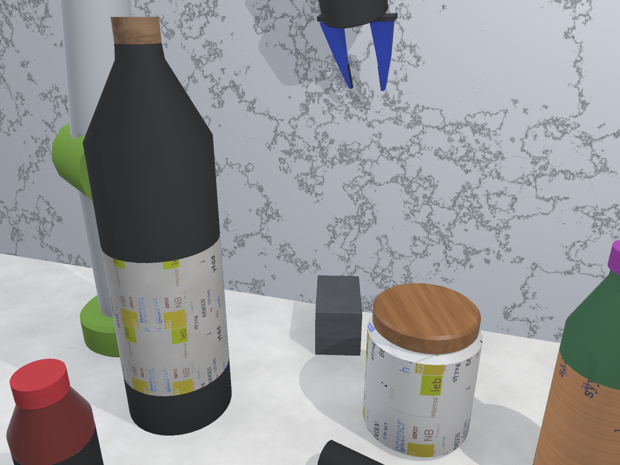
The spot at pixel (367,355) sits 40 cm from the camera.
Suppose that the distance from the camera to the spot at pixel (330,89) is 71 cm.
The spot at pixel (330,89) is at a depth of 71 cm.
